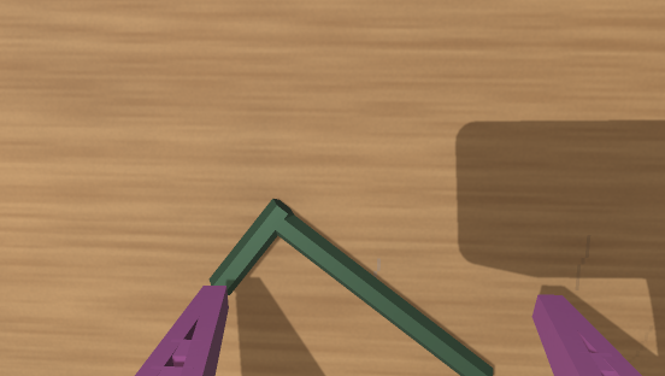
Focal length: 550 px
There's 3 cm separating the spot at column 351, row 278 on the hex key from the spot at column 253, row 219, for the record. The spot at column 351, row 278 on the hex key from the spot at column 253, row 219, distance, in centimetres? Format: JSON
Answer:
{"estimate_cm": 3}
